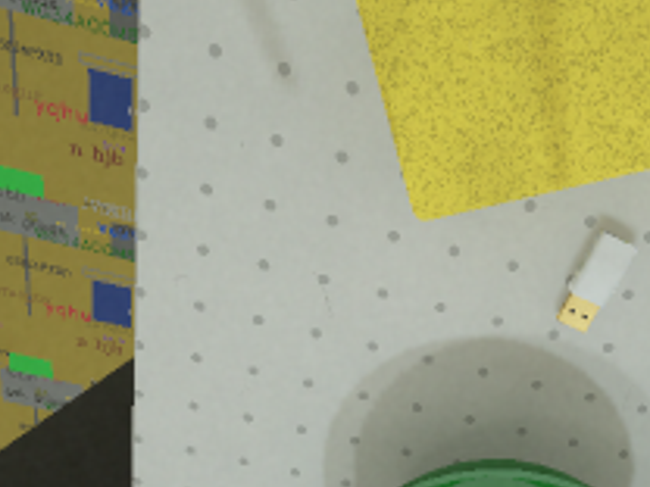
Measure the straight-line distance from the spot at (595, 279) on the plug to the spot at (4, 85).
115.2 cm.

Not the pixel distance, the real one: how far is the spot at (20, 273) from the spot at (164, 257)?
110.6 cm.

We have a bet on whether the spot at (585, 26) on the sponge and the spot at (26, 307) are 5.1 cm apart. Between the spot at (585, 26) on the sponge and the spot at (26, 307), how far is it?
127.2 cm.

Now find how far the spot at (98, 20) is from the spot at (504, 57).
103.7 cm.

